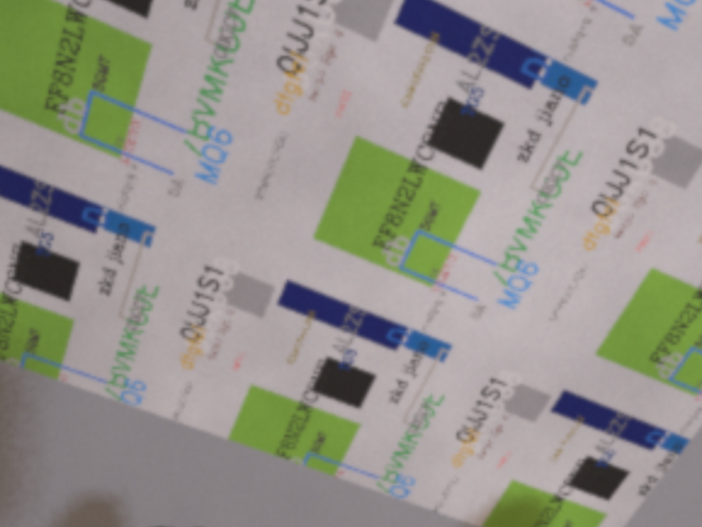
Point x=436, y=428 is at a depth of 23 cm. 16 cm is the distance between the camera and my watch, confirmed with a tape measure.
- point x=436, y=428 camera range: 23 cm
